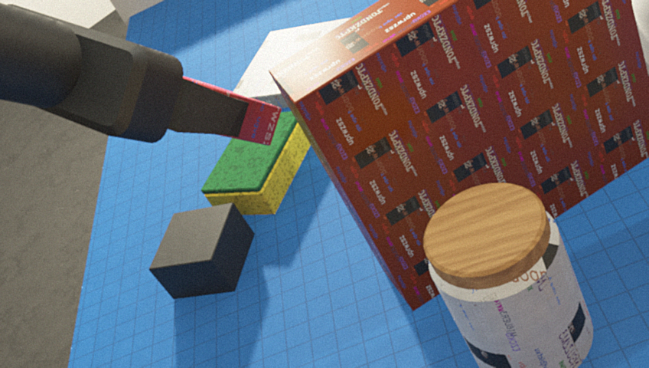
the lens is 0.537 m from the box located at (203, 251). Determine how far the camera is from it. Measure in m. 0.537 m.
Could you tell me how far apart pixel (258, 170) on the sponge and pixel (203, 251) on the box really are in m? 0.078 m.
